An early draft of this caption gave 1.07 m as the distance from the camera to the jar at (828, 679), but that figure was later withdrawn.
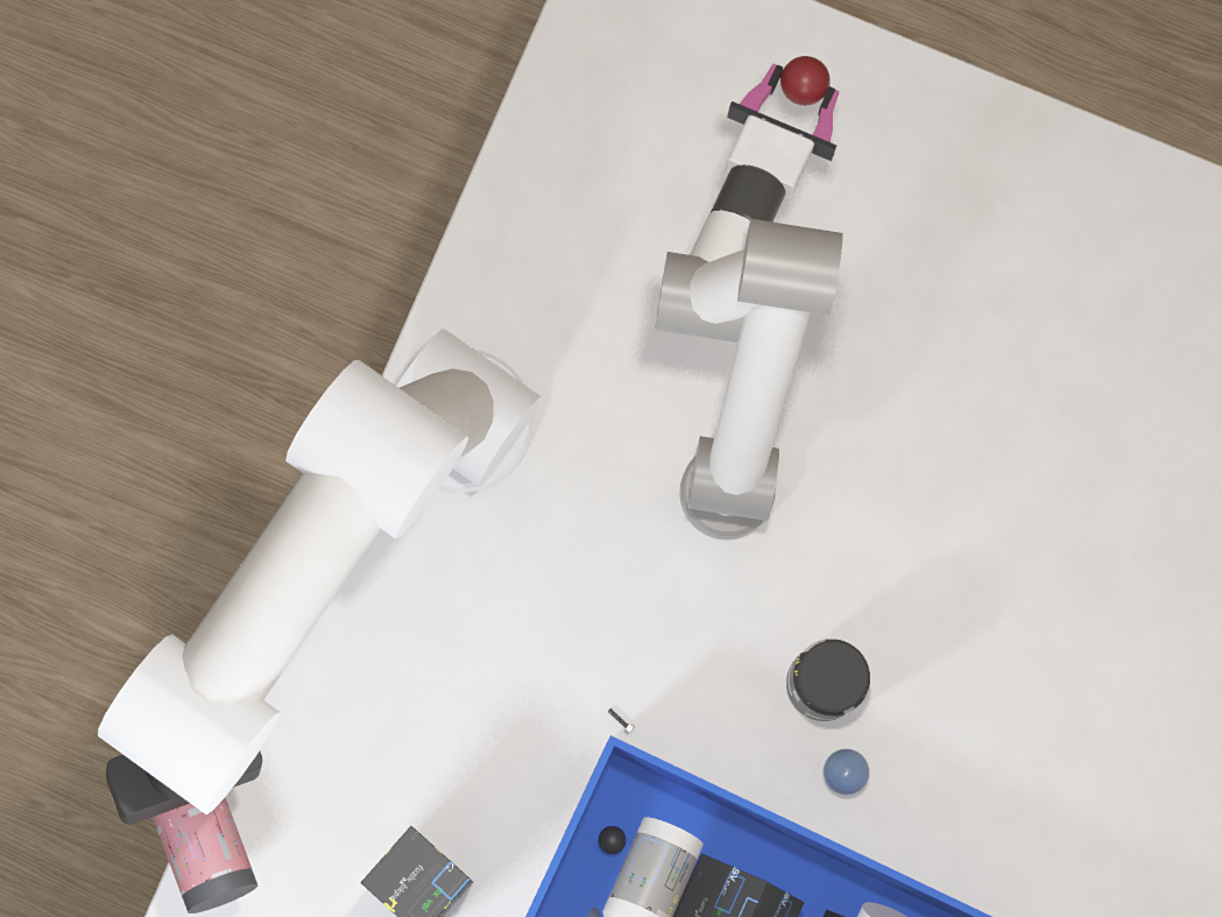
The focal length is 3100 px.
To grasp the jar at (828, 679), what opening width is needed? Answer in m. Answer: 0.08 m
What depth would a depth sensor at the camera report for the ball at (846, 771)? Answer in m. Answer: 2.84 m
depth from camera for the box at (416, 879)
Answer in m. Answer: 2.68 m
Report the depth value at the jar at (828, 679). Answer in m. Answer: 2.8 m
